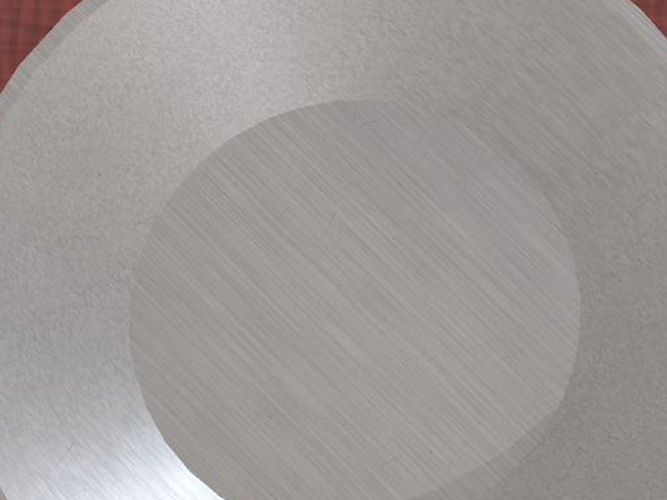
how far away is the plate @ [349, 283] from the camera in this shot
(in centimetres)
80.9 cm
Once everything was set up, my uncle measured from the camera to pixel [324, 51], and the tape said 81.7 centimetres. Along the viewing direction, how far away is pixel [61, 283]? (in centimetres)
80.7 cm
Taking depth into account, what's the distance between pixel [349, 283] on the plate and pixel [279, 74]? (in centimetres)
4 cm
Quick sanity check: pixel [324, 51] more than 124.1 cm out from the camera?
no
